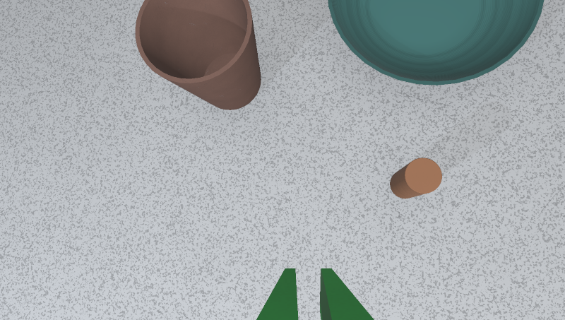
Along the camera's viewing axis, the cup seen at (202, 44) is 32.6 cm out.
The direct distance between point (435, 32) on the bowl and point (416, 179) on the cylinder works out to 15 cm.
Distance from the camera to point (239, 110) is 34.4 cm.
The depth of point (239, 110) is 34.4 cm.
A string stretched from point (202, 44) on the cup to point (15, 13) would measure 21.7 cm.
